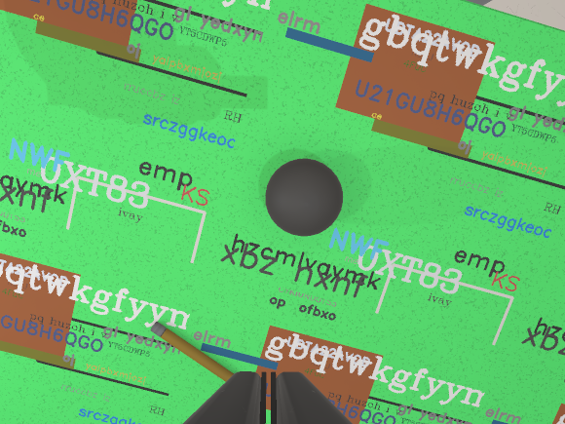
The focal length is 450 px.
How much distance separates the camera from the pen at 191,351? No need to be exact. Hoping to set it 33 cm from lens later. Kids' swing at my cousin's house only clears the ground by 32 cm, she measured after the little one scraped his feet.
~44 cm.
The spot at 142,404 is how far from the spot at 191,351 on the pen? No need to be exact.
~9 cm.
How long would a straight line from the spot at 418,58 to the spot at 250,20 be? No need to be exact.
~15 cm.
